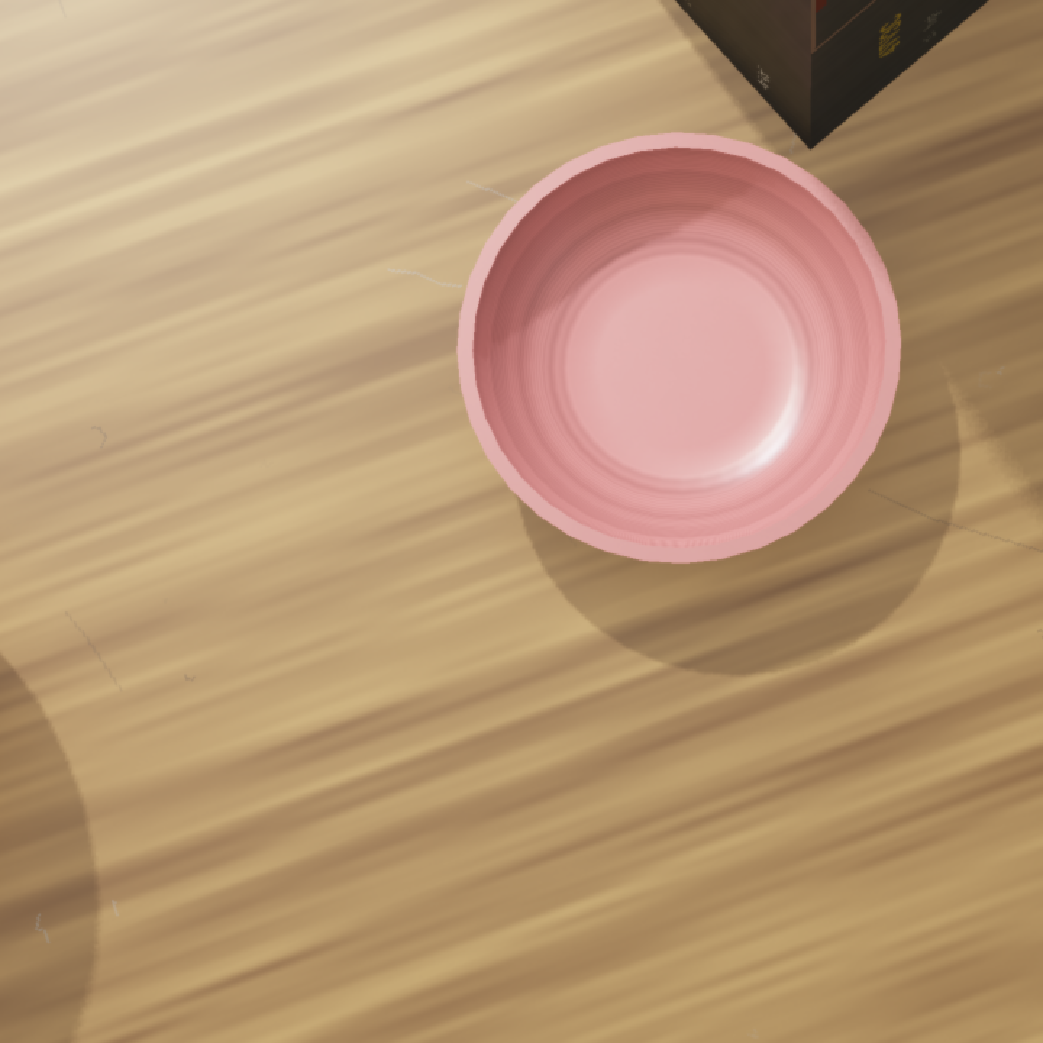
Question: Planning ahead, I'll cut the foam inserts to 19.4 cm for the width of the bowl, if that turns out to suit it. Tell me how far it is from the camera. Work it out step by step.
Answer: Actual size ≈ 8.5 cm
Opposite edges: (483, 445), (875, 249)
Size in pixels = √((875 - 483)² + (445 - 249)²) = 438 px
Focal length ≈ 4890 px
Distance from the camera = focal length × actual size / size in pixels = 4890 × 8.5 / 438 = 94.9 cm
